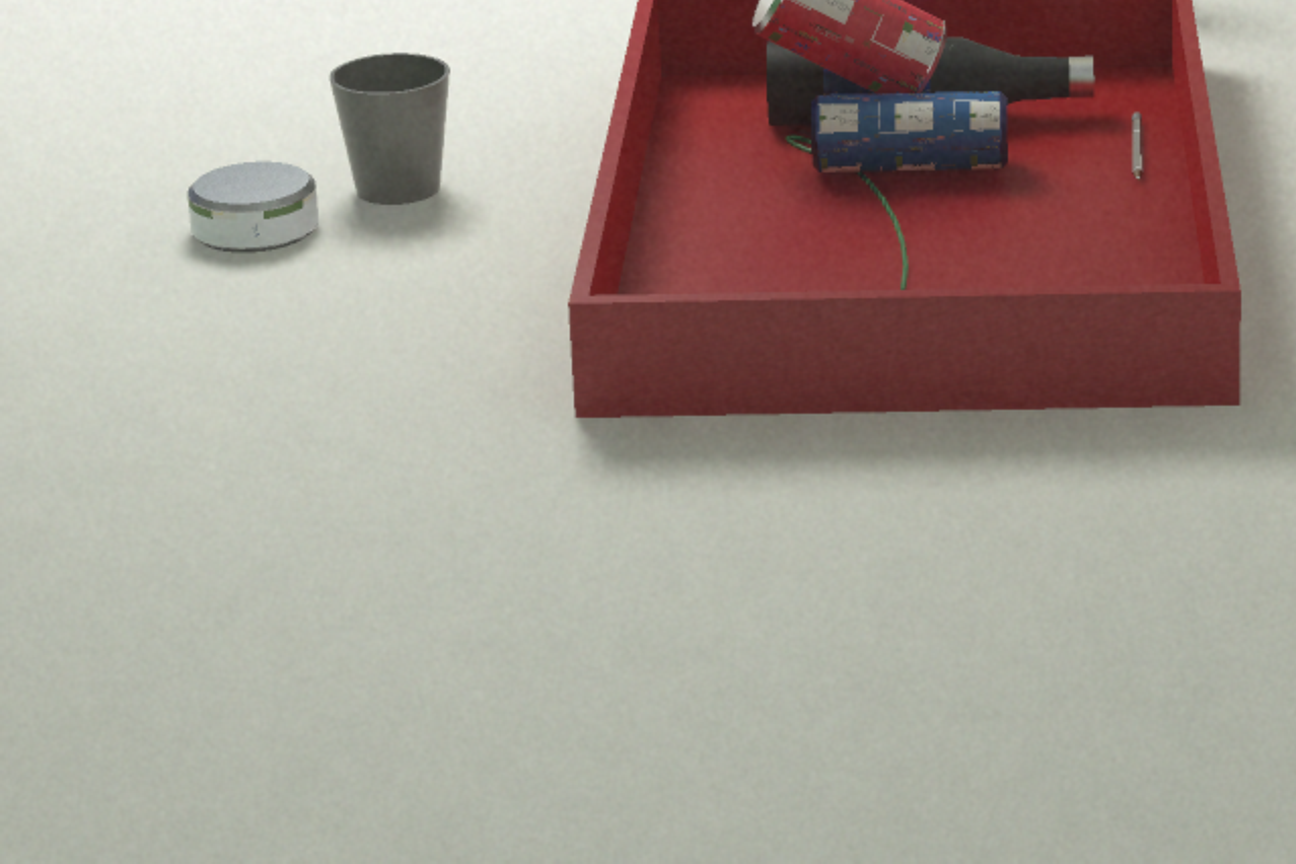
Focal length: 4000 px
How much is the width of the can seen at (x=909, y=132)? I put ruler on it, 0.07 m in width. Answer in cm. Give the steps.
Actual span = 7.0 cm (from the question)
There's nothing to calculate: the width is 7.0 cm.
